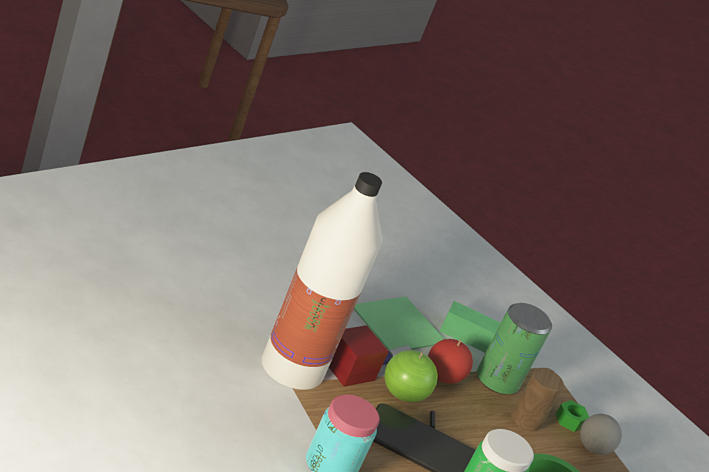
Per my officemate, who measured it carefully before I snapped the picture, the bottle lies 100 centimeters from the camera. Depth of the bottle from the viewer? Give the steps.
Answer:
Depth ≈ 100.0 cm (given)
There's nothing to calculate: the depth is 100.0 cm.
